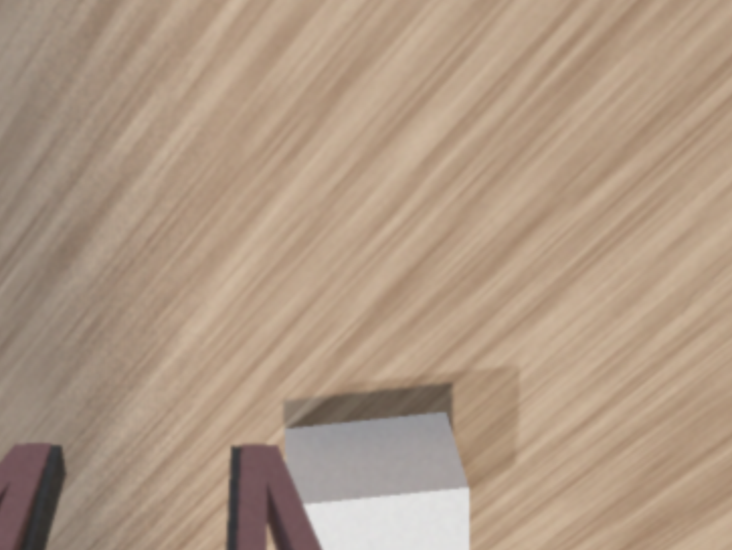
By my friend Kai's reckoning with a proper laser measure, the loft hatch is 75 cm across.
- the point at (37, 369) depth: 17 cm.
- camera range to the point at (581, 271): 17 cm.
